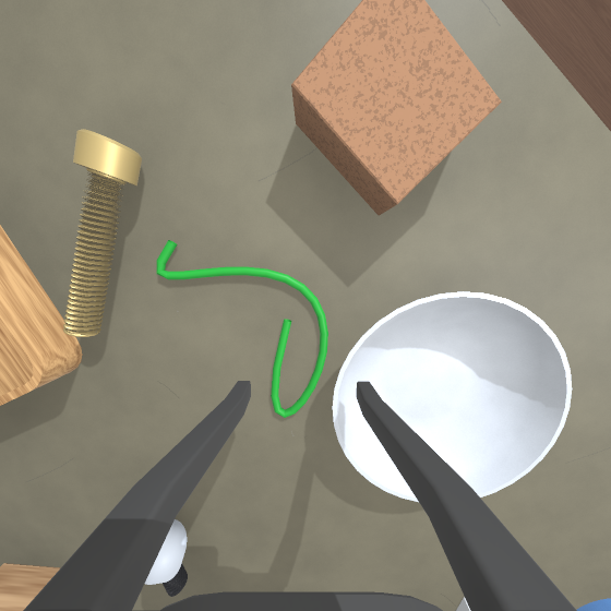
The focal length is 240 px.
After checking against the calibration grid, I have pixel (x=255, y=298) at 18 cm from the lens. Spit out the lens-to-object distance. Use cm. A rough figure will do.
18 cm
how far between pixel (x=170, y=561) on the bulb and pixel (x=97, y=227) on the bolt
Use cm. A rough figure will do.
25 cm
